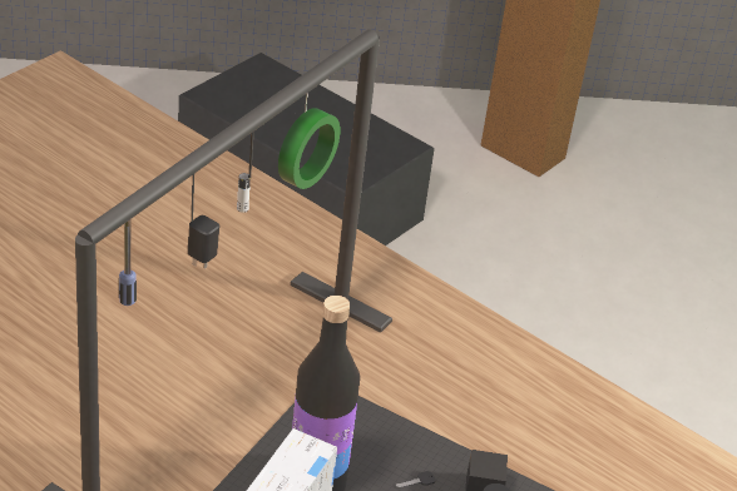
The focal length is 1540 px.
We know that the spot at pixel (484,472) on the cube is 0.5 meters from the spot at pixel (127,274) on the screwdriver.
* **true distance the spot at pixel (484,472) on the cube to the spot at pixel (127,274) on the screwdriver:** 0.5 meters
